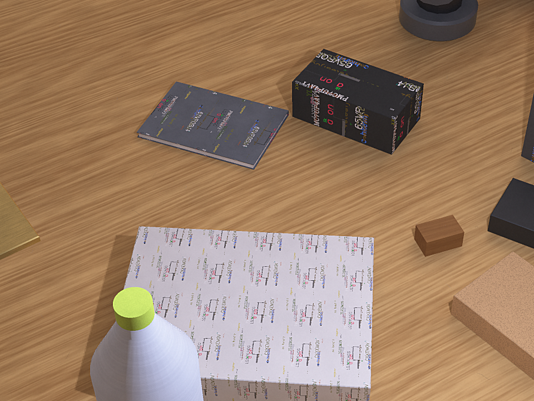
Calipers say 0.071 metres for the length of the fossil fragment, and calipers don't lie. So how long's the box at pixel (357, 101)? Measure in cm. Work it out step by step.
Distance from the camera ≈ 136.3 cm
Opposite edges: (296, 77), (417, 122)
Size in the image = √((417 − 296)² + (122 − 77)²) = 129 px
Focal length ≈ 1020 px
Physical size = distance from the camera × size in the image ÷ focal length = 136.3 × 129 ÷ 1020 = 17.2 cm
